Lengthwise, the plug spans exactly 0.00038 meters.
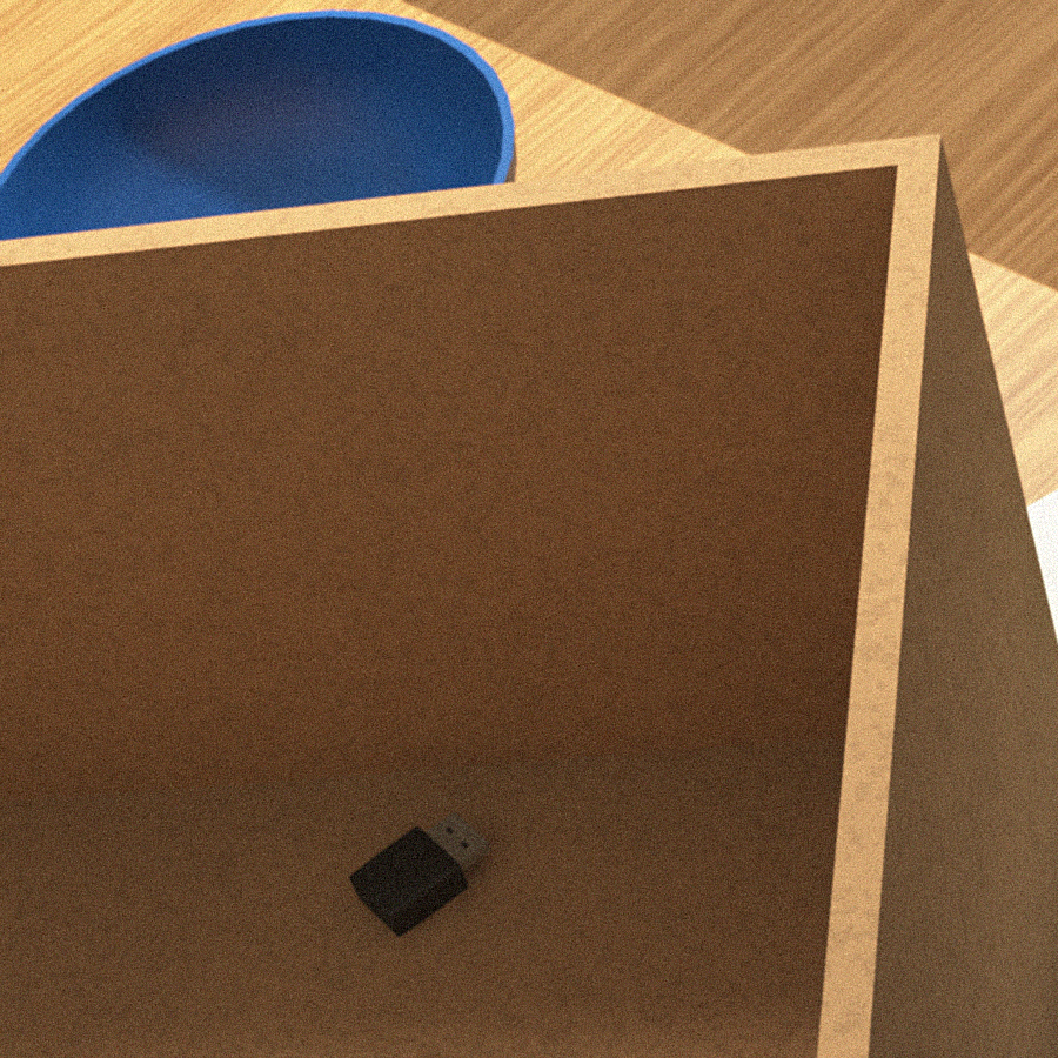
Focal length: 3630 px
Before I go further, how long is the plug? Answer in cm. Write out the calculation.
0.00038 meters can't be right, so I'll go by the picture.
Depth ≈ 82.7 cm
Endpoints: (370, 910), (476, 831)
Apparent size = √((476 − 370)² + (910 − 831)²) = 132 px
Physical size = depth × apparent size ÷ focal length = 82.7 × 132 ÷ 3630 = 3.0 cm
